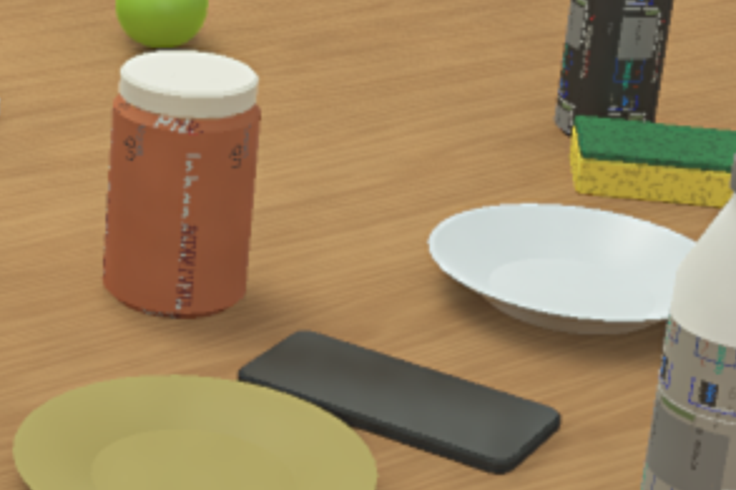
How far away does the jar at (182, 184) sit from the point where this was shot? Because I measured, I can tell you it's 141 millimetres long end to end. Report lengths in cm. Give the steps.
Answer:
Physical size = 14.1 cm (from the question)
Edge pixels: (169, 318), (191, 52)
Apparent size = √((191 − 169)² + (318 − 52)²) = 267 px
Focal length ≈ 2180 px
Depth = focal length × physical size / apparent size = 2180 × 14.1 / 267 = 115.1 cm
